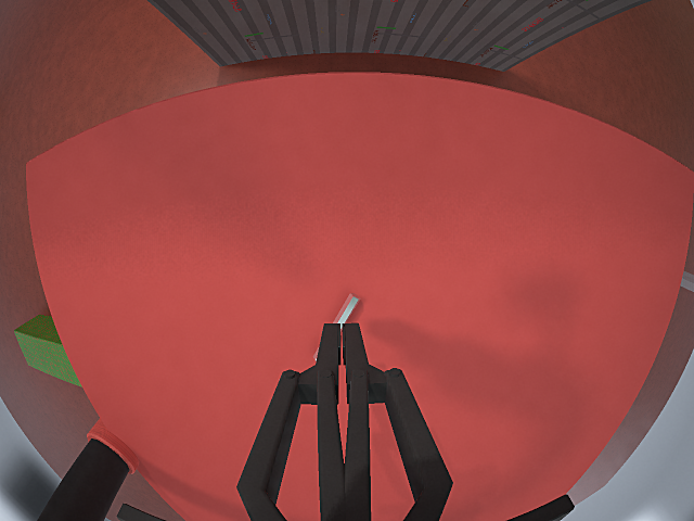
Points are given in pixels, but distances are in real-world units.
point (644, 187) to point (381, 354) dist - 34.2 cm
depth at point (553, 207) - 17.5 cm
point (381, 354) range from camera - 20.1 cm
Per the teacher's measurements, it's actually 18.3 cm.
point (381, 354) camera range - 18.3 cm
